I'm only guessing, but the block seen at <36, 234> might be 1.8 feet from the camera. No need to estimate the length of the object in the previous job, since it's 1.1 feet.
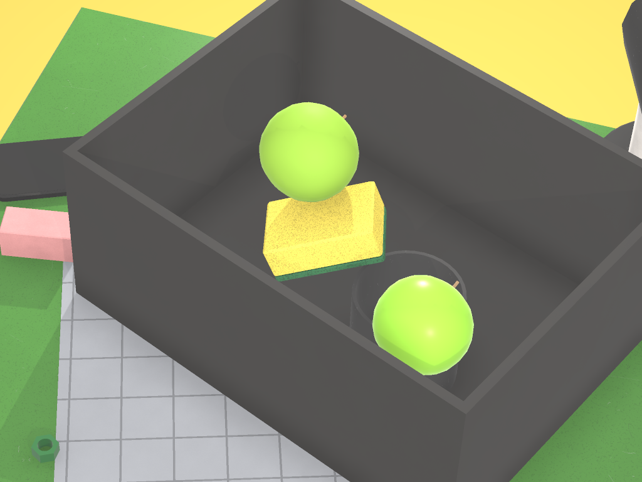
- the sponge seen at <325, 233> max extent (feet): 0.3
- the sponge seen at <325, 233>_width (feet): 0.2
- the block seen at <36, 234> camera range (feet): 5.3
